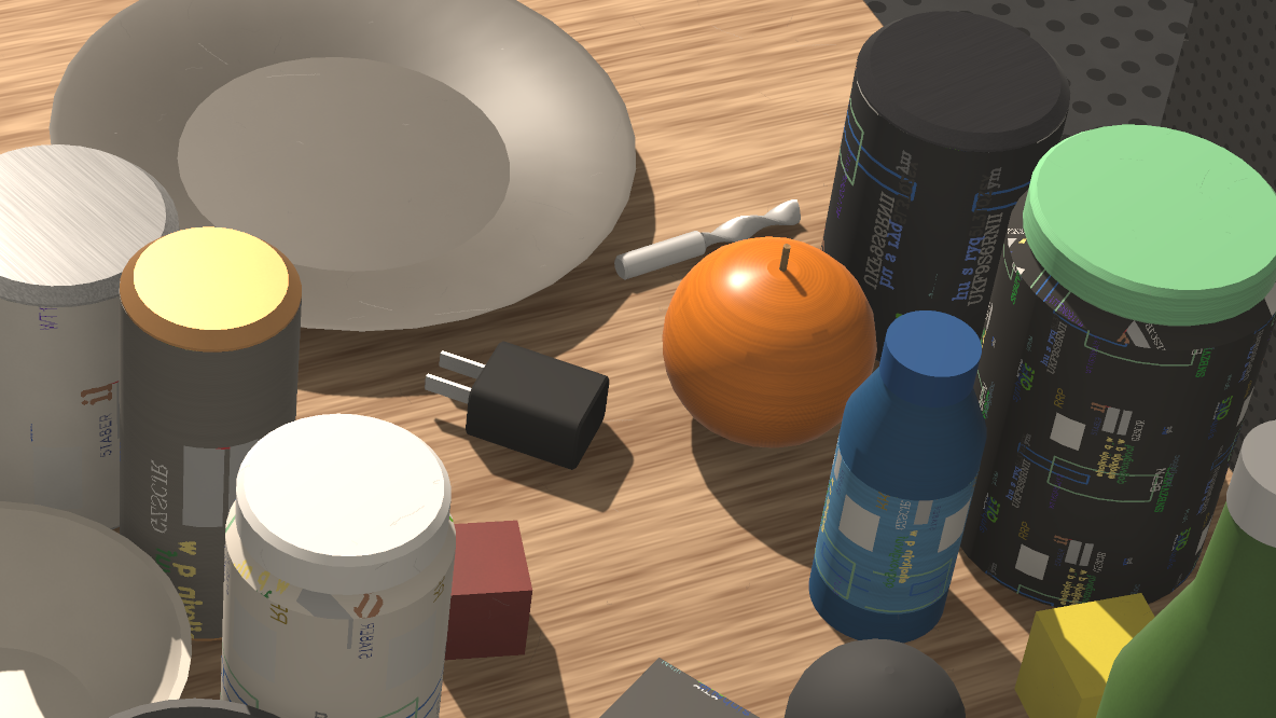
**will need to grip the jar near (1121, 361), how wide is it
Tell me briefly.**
0.088m wide.

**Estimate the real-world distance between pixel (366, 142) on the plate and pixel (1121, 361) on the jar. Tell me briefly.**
About 0.338m apart.

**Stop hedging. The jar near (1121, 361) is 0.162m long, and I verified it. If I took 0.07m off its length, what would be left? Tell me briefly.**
That comes to 0.092m.

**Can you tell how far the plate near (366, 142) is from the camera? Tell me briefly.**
The camera is 1.234m from the plate near (366, 142).

